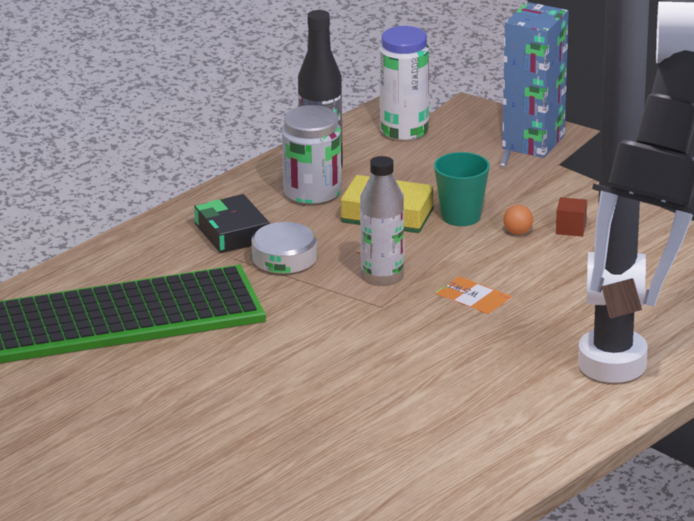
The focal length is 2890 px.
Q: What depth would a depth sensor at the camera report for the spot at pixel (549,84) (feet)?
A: 13 ft
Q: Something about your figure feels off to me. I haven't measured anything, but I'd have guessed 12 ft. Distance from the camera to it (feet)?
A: 13 ft
